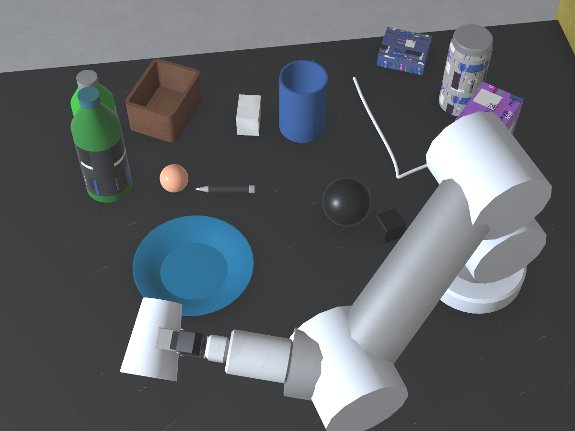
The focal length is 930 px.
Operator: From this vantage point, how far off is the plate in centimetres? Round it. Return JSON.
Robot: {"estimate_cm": 133}
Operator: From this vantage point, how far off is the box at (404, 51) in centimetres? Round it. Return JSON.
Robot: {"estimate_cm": 157}
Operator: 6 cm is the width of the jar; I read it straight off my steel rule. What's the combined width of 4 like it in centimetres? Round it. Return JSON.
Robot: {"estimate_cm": 24}
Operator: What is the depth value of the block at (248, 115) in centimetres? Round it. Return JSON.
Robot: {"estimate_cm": 137}
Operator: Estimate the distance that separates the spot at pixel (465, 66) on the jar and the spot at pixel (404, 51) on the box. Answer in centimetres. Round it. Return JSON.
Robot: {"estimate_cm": 16}
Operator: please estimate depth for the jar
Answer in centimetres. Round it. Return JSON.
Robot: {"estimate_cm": 134}
